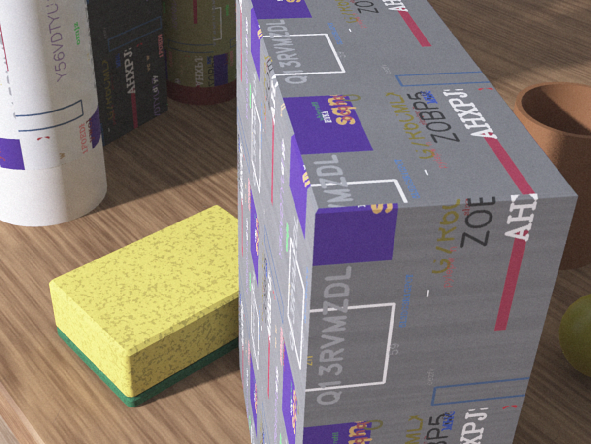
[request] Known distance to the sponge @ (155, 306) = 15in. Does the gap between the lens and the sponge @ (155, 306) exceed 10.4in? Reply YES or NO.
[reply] YES
